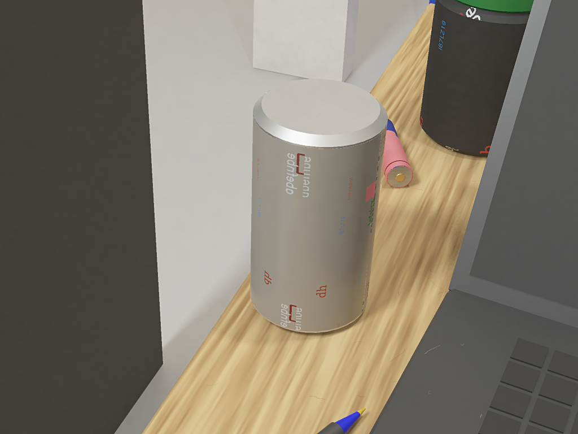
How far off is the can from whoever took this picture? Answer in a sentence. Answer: The distance between the lens and the can is 0.438 m.
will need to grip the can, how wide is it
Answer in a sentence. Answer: The can has a width of 0.064 m.
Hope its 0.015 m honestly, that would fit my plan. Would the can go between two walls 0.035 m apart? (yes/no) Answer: No
